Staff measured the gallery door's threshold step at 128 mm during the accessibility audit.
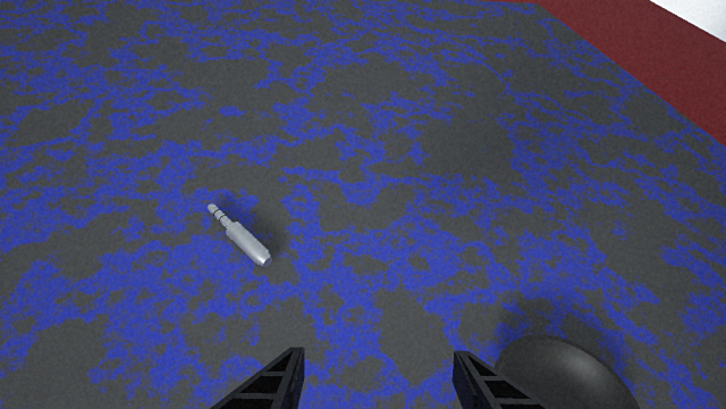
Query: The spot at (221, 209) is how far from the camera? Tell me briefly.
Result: Roughly 328 mm.
